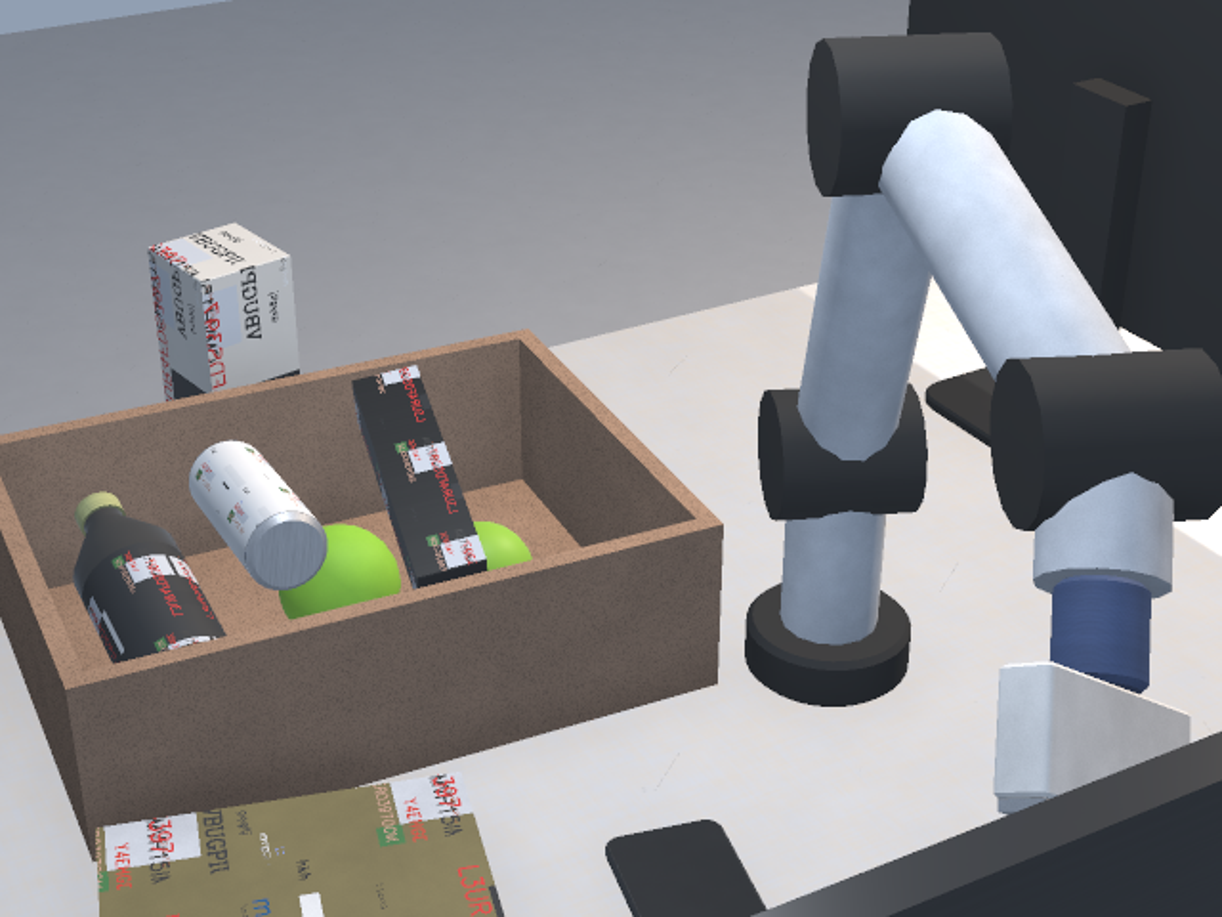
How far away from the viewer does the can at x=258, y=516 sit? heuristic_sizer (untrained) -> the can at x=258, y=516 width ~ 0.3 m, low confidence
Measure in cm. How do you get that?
Real span ≈ 5.2 cm
Opposite edges: (224, 540), (291, 489)
Span in pixels = √((291 − 224)² + (540 − 489)²) = 84 px
Focal length ≈ 2020 px
Depth = focal length × real span ÷ span in pixels = 2020 × 5.2 ÷ 84 = 125.0 cm
